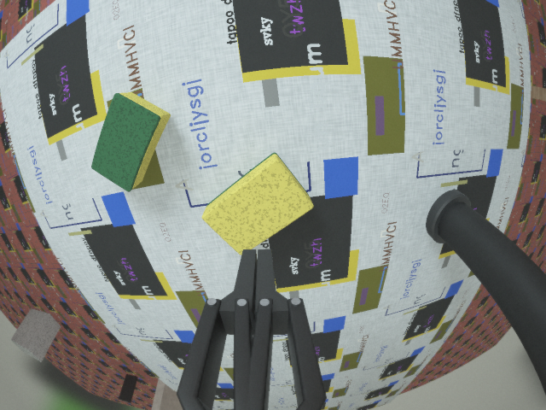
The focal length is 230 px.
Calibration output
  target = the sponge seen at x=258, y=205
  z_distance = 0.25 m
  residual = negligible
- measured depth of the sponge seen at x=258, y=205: 0.25 m
